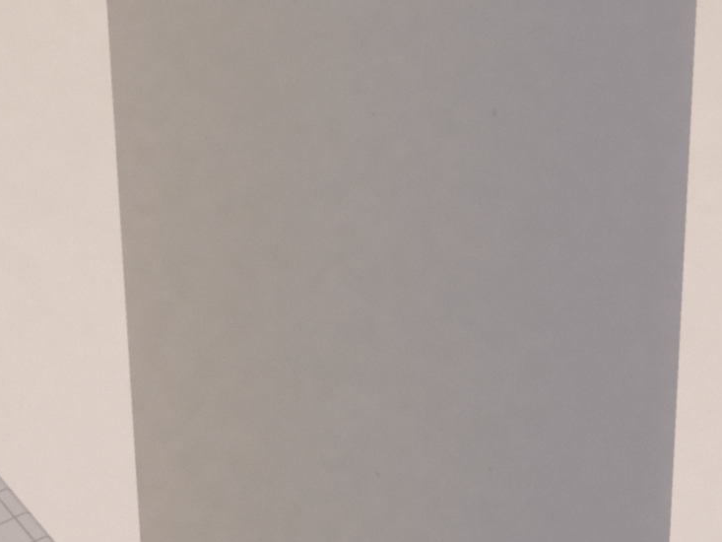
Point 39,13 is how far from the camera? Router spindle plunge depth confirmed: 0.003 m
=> Somewhere near 2.822 m.
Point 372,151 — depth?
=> The camera is 0.415 m from point 372,151.
